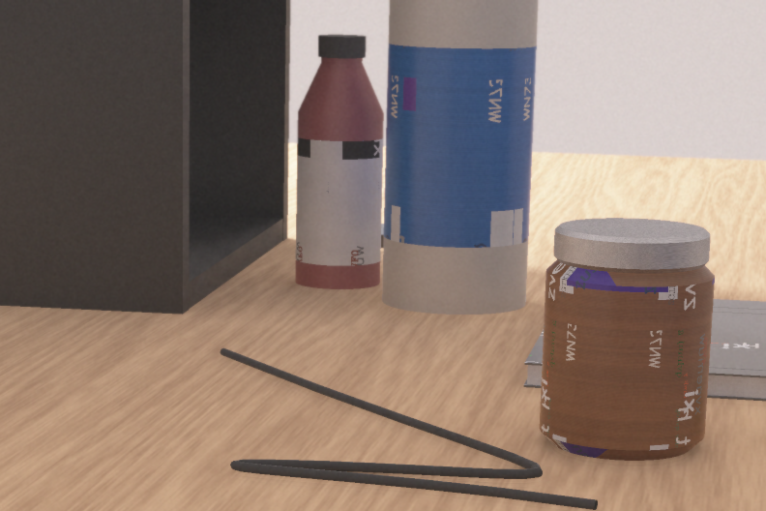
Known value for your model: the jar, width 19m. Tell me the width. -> It looks closer to 0.072m, so I'd double-check that 19m.
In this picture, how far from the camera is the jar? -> 0.906m
